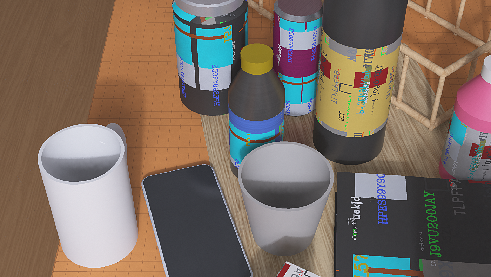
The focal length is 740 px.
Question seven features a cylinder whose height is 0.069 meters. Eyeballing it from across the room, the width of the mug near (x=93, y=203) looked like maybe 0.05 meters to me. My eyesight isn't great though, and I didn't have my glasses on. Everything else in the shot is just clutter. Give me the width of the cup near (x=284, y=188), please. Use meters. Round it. 0.08
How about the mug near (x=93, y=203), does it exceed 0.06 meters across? Yes.
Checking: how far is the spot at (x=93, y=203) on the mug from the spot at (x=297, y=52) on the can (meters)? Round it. 0.27
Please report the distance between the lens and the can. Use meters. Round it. 0.76
